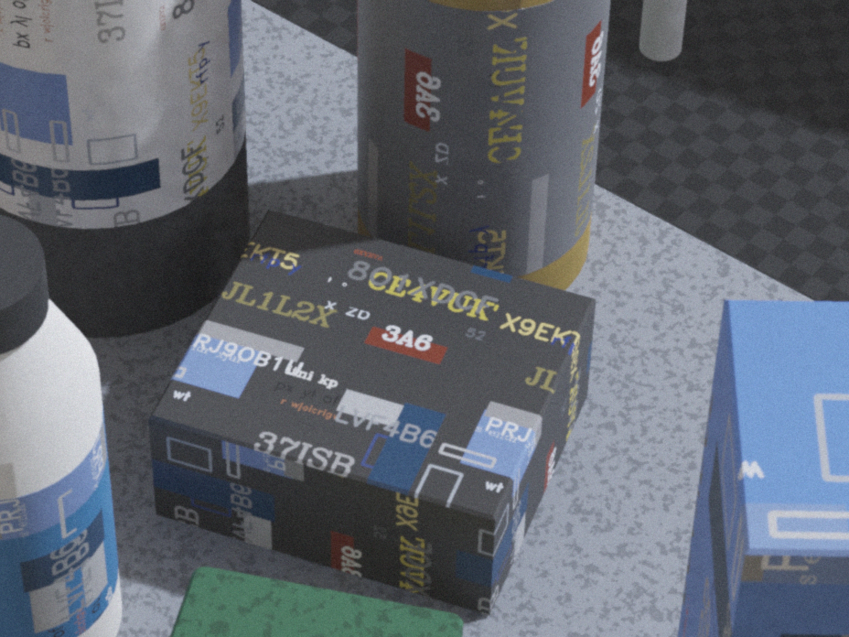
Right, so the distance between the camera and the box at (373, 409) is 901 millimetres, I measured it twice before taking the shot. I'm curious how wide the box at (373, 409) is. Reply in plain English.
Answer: The physical width of the box at (373, 409) comes out to 124 millimetres.
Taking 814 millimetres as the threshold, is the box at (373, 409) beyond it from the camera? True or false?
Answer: true
